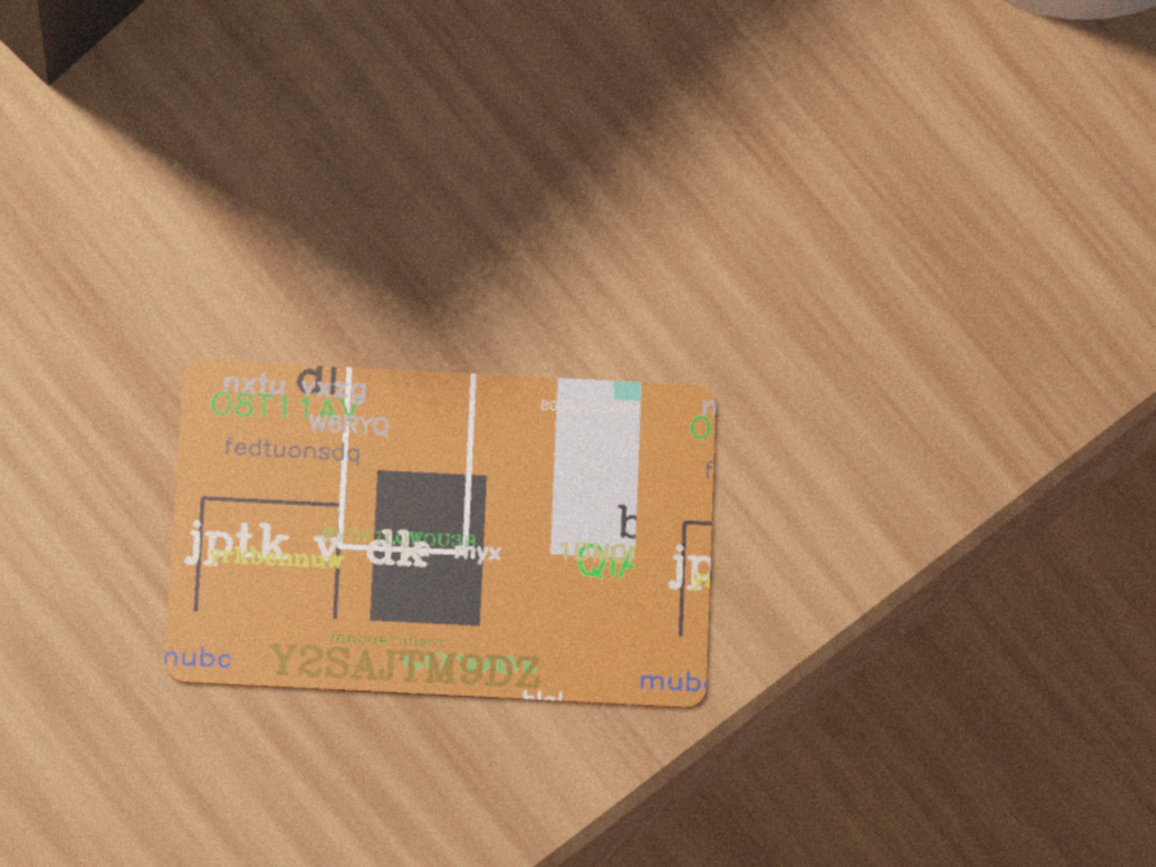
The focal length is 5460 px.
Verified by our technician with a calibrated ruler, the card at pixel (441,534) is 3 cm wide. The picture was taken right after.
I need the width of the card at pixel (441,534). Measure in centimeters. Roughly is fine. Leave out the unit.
3
